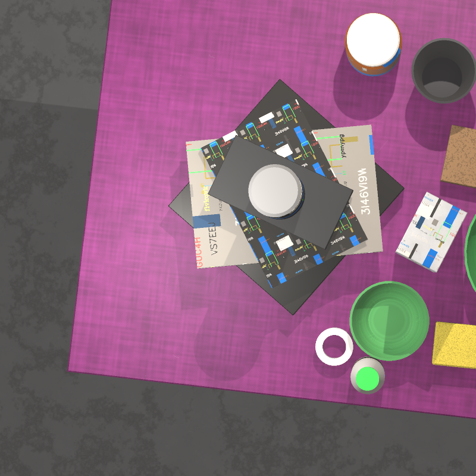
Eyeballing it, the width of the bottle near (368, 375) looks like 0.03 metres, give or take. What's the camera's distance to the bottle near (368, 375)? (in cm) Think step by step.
Real size: about 4.4 cm
Edge pixels: (350, 375), (384, 375)
Apparent size = 384 - 350 = 34 px
Focal length: about 1890 px
Distance from the camera = focal length * real size / apparent size = 1890 * 4.4 / 34 = 244.6 cm
